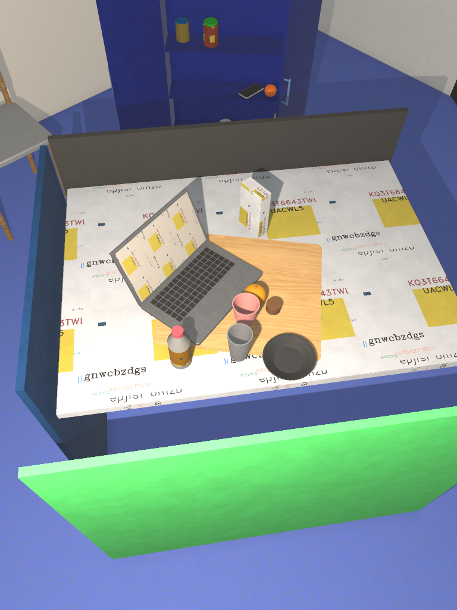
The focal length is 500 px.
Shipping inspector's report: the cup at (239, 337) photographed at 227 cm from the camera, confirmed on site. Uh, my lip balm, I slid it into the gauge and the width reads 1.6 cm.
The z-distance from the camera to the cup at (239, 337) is 227 cm.
